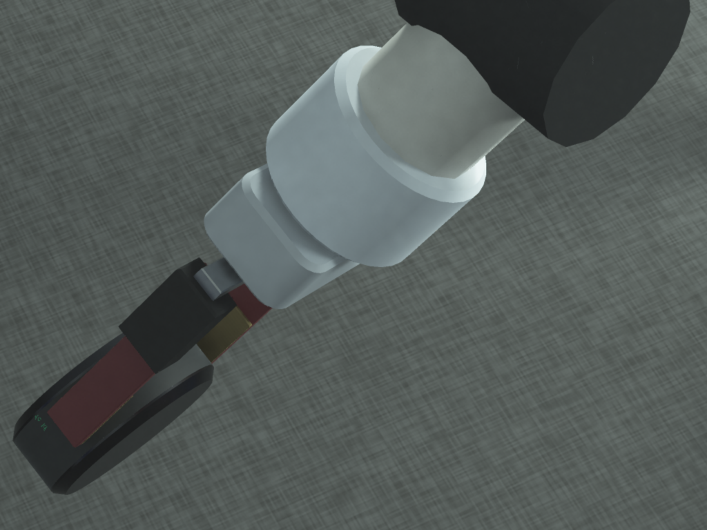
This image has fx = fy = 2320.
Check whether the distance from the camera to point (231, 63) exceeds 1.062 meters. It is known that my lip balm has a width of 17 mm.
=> Yes
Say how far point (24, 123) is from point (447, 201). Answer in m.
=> 0.577 meters
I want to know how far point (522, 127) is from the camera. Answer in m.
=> 1.361 meters
